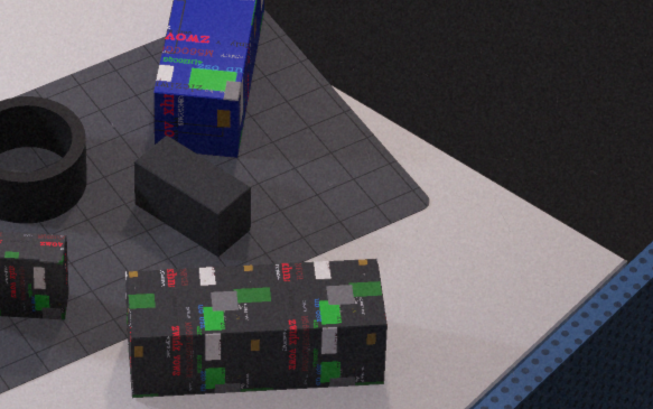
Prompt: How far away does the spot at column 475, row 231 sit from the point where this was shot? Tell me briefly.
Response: Roughly 2.87 m from the viewpoint.

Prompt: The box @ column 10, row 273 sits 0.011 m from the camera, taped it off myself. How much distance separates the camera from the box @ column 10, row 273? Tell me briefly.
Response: It looks closer to 2.76 m, so I'd double-check that 0.011 m.

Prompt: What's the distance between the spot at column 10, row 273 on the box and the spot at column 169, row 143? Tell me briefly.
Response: approx 0.19 m

